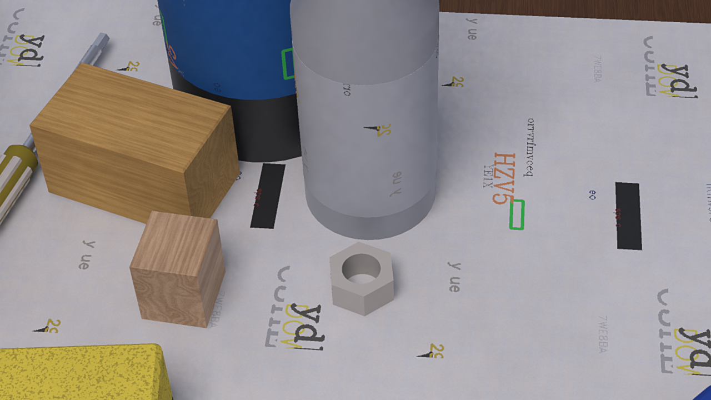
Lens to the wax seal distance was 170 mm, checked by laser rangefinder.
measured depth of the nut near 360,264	587 mm
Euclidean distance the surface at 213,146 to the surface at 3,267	105 mm
